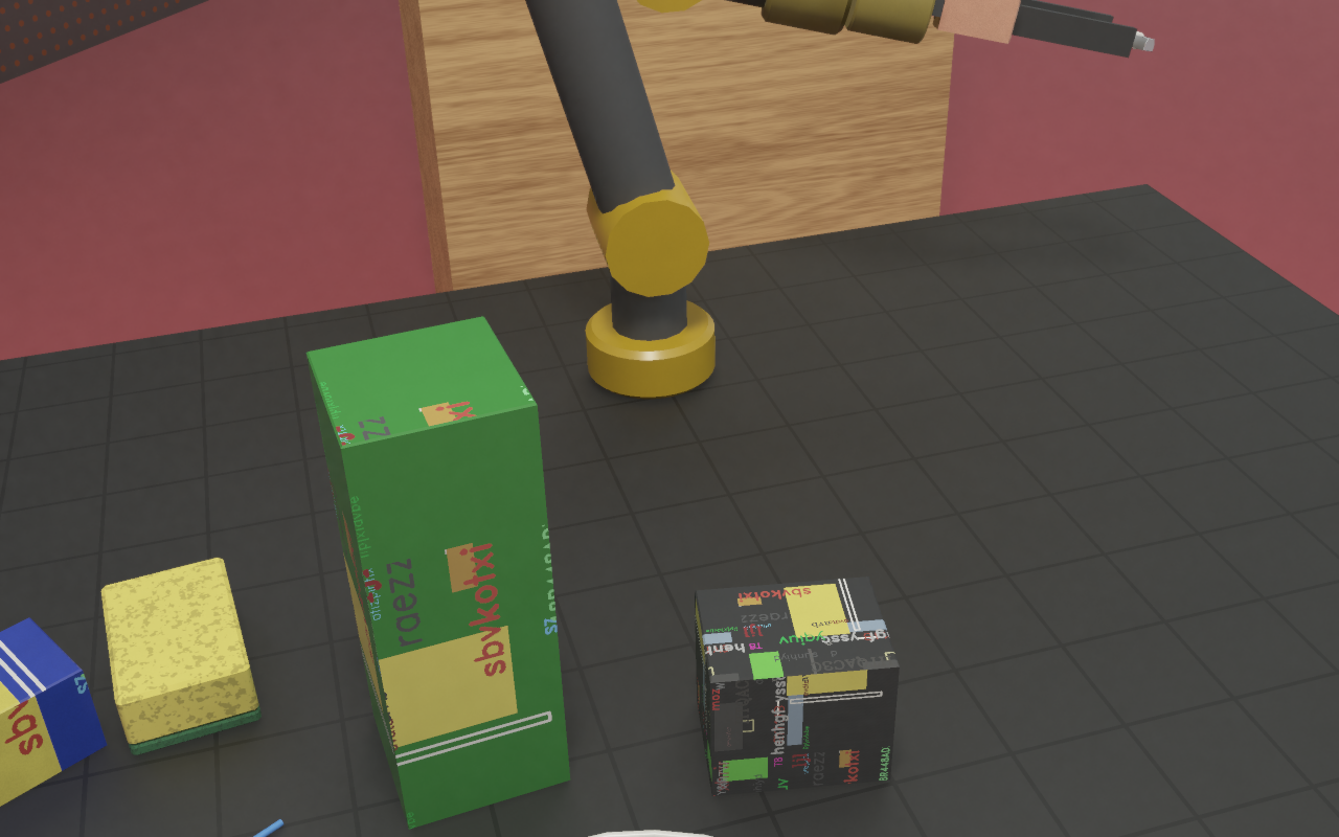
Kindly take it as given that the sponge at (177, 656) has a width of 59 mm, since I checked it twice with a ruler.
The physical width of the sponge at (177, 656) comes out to 59 mm.
